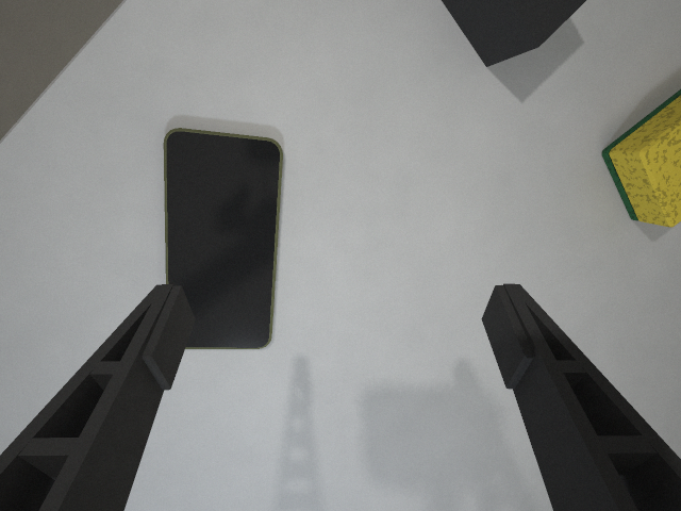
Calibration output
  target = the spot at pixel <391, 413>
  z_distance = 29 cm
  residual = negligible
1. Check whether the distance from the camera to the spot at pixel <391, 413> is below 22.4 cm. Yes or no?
No
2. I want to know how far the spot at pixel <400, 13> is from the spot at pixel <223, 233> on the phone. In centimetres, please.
16.4 cm
